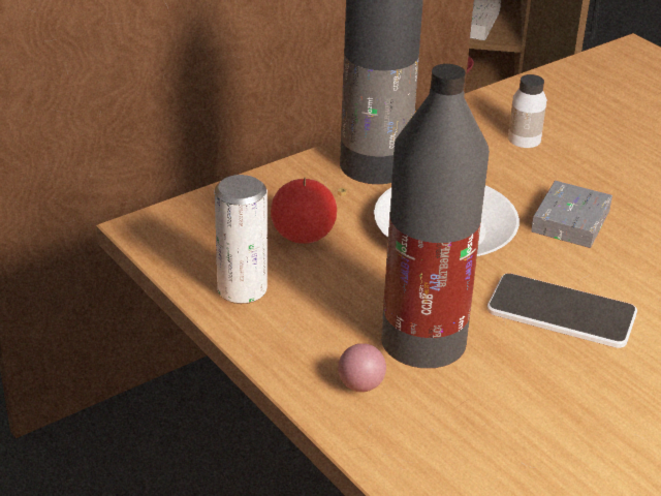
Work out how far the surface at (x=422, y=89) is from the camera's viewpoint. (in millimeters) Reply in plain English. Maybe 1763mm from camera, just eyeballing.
Depth: 2238mm.
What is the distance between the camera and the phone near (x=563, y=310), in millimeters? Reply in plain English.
Roughly 1357mm.
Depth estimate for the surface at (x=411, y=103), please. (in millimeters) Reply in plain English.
1519mm.
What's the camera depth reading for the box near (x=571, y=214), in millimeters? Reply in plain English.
About 1477mm from the camera.
